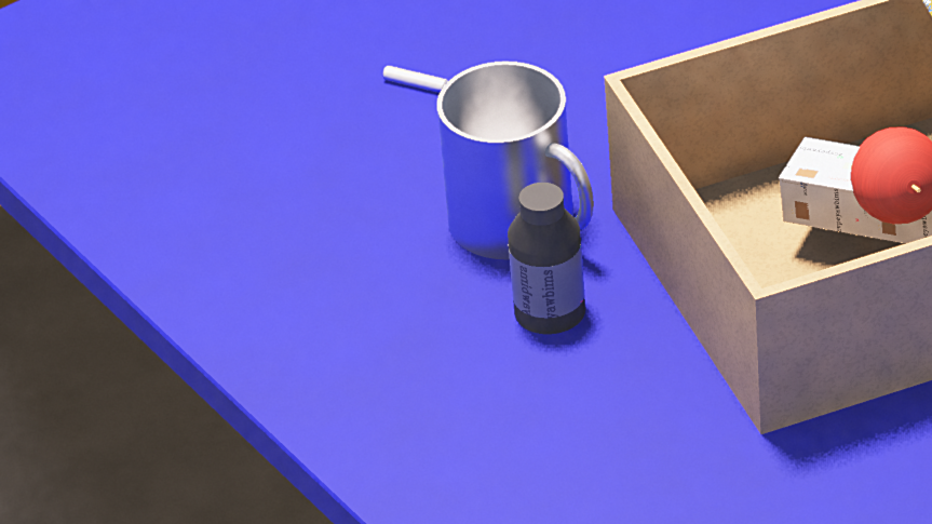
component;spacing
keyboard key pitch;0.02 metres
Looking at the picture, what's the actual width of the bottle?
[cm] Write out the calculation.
Distance ≈ 339.6 cm
Edges: (510, 260), (581, 255)
Apparent size = √((581 - 510)² + (260 - 255)²) = 71 px
Focal length ≈ 5000 px
Real size = distance · apparent size / focal length = 339.6 · 71 / 5000 = 4.8 cm
